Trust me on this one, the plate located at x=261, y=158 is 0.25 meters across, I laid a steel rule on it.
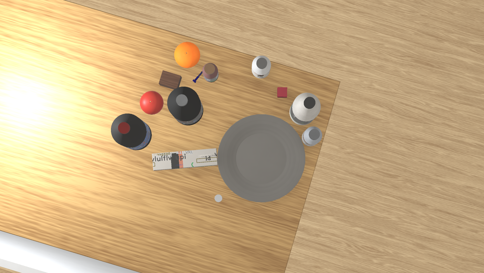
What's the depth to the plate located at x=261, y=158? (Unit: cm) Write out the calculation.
True size = 25.0 cm (given)
Edges: (217, 158), (305, 158)
Size in pixels = 305 − 217 = 88 px
Focal length ≈ 970 px
Depth = focal length × true size ÷ size in pixels = 970 × 25.0 ÷ 88 = 275.6 cm
